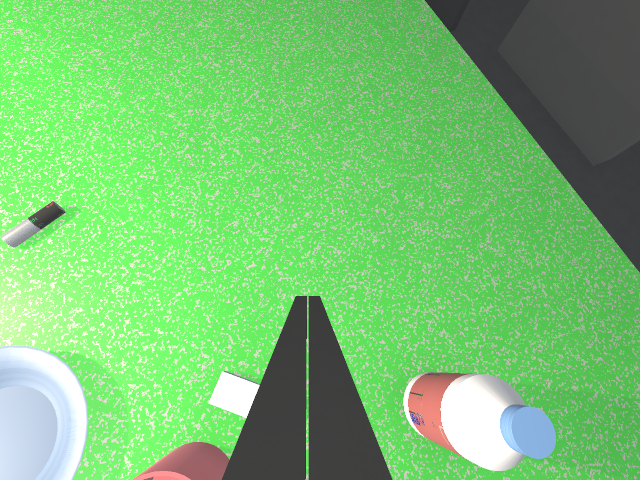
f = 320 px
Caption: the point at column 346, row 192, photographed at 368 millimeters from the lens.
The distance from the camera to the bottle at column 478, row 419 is 194 millimeters.
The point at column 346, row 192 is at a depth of 368 millimeters.
